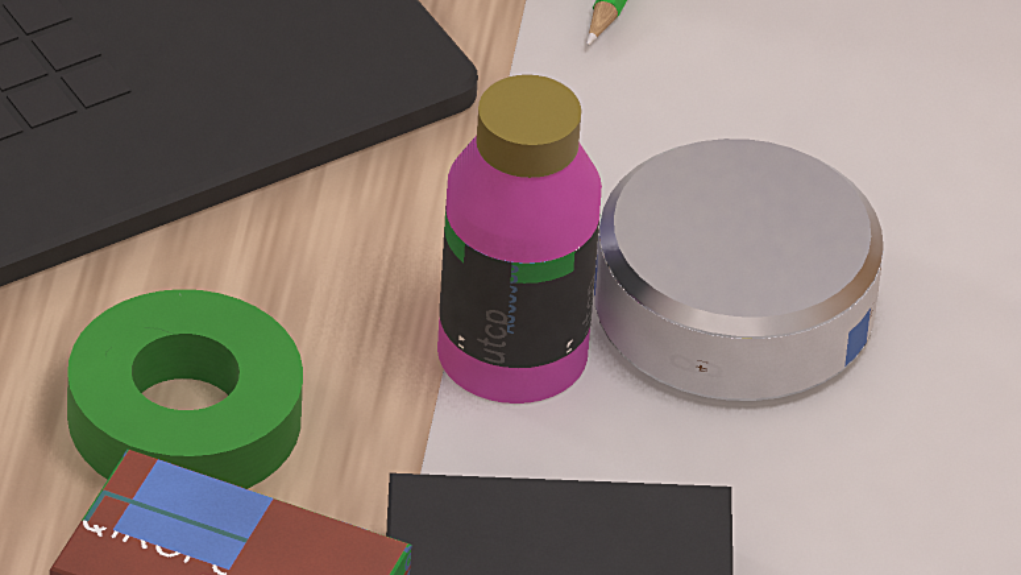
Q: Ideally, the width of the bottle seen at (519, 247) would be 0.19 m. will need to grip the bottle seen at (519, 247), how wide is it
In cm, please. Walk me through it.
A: Distance ≈ 204.4 cm
Endpoints: (445, 234), (597, 244)
Apparent size = √((597 - 445)² + (244 - 234)²) = 152 px
Focal length ≈ 6970 px
Physical size = distance × apparent size / focal length = 204.4 × 152 / 6970 = 4.5 cm
